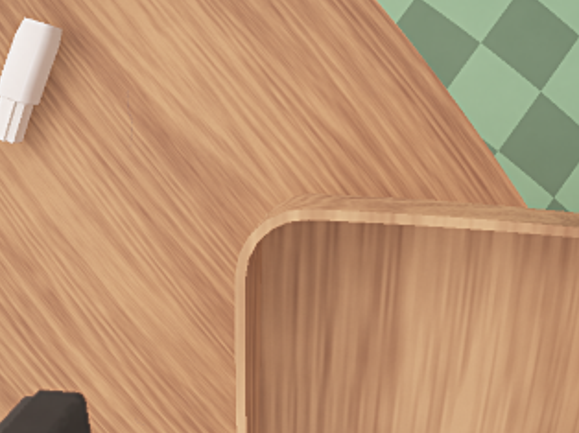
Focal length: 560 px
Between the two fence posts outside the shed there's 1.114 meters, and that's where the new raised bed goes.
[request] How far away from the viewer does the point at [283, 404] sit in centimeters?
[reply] 20.2 cm
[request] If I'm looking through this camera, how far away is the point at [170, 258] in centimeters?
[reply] 20 cm
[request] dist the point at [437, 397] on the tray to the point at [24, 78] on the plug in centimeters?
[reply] 18.9 cm
